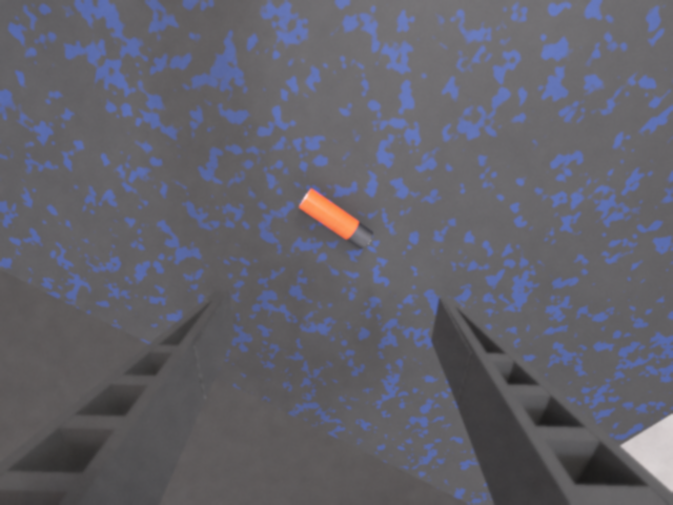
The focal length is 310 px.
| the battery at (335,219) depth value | 0.2m |
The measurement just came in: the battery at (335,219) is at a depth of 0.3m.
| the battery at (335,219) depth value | 0.3m |
